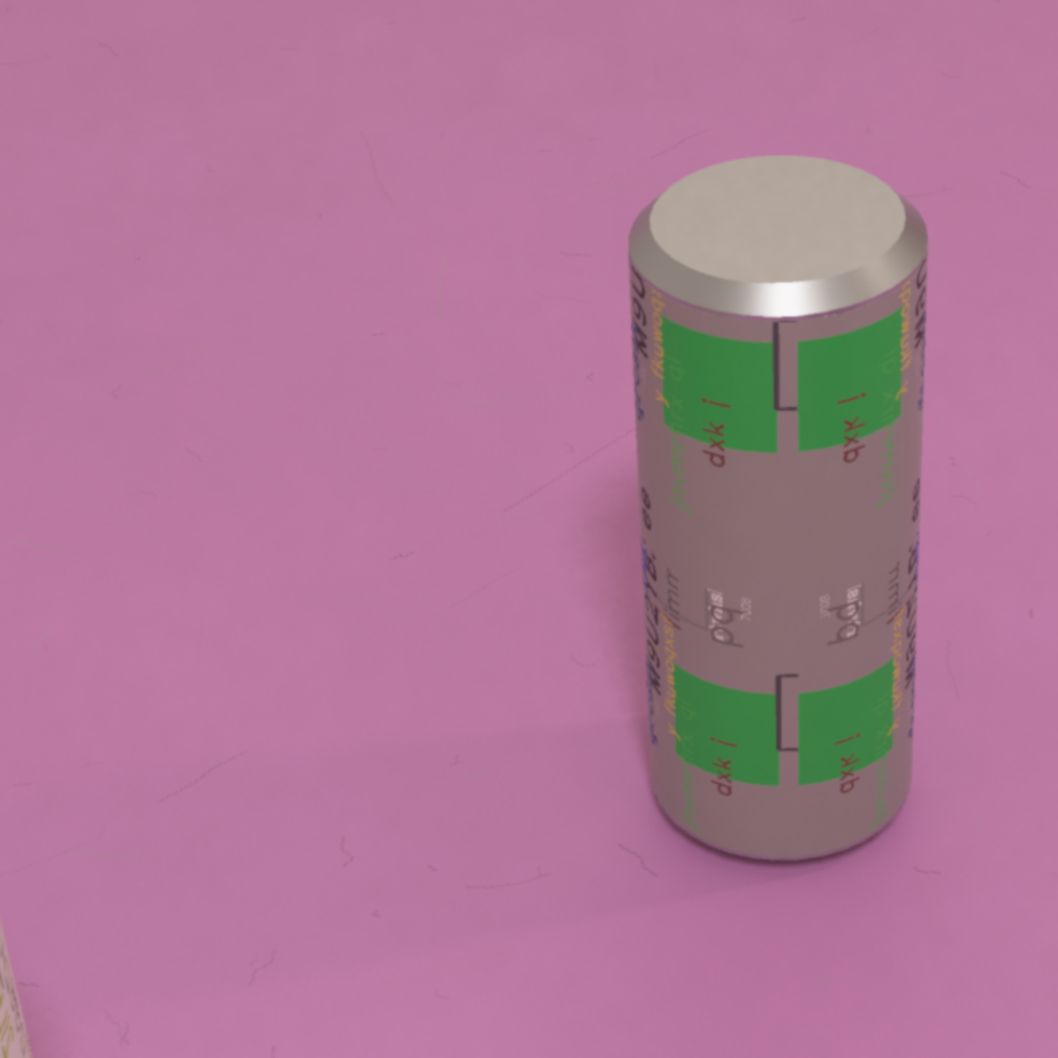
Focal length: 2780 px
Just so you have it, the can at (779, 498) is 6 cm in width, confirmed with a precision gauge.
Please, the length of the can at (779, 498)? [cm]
Around 16.1 cm.

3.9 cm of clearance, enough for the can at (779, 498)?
No.

